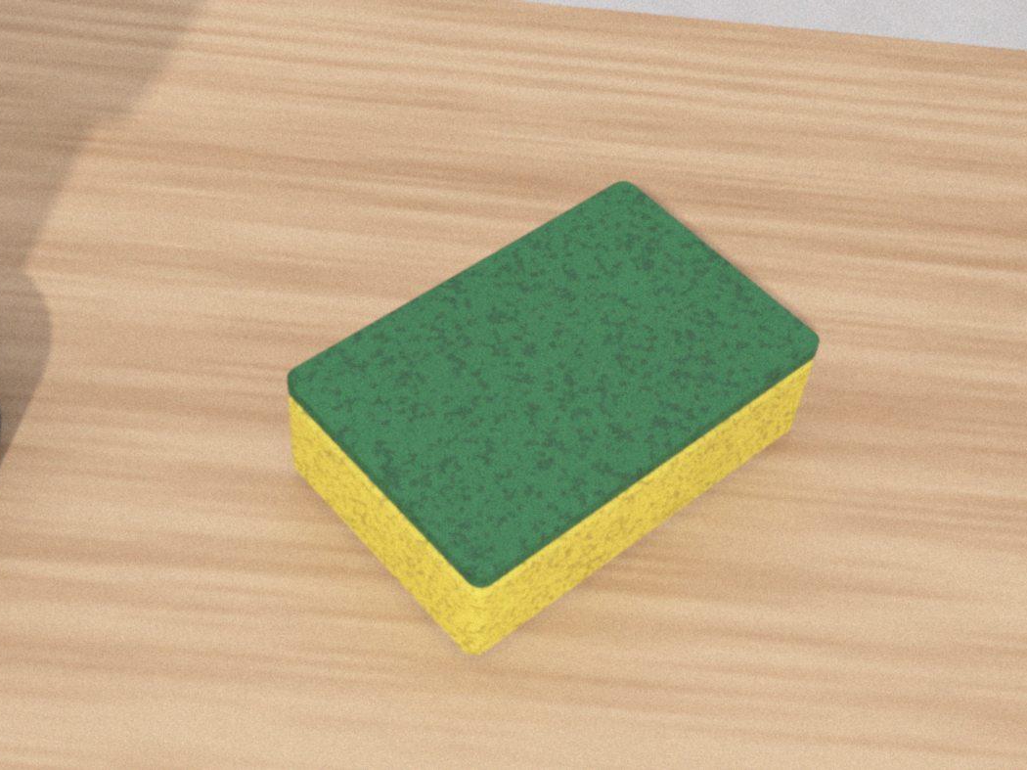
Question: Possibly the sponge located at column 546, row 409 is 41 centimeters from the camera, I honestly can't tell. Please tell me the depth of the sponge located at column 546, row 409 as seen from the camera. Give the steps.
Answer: True size ≈ 10.5 cm
Opposite edges: (355, 534), (729, 262)
Size in pixels = √((729 − 355)² + (534 − 262)²) = 462 px
Focal length ≈ 1550 px
Depth = focal length × true size ÷ size in pixels = 1550 × 10.5 ÷ 462 = 35.2 cm
